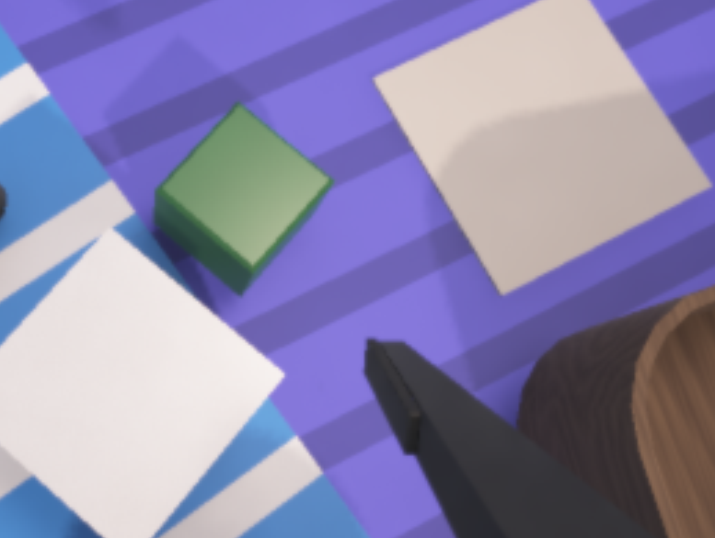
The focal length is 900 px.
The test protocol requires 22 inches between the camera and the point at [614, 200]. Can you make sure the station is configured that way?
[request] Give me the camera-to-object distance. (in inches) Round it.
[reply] 13 inches
